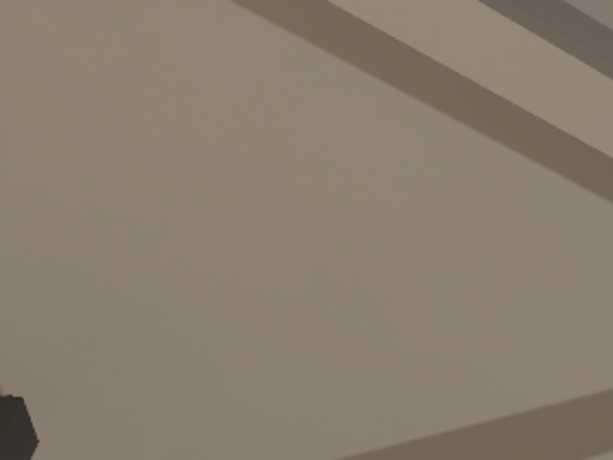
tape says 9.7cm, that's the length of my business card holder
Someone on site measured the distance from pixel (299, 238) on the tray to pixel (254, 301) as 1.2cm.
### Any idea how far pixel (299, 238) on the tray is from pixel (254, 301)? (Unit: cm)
1.2cm.

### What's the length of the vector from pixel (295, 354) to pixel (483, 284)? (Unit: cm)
2.7cm.

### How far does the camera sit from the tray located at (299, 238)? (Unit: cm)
10.7cm.

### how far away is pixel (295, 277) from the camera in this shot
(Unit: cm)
11.1cm.

